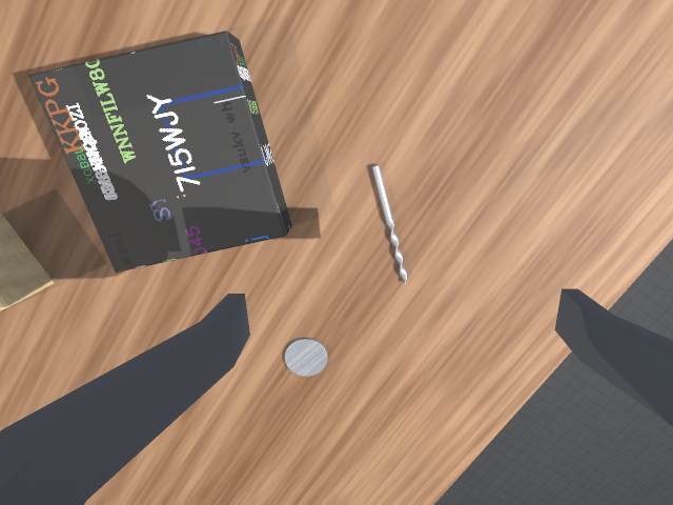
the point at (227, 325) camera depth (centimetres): 11.3
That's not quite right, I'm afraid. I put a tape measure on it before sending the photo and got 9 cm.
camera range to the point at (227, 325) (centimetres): 9
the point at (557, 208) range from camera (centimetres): 16.4
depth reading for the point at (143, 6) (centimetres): 15.1
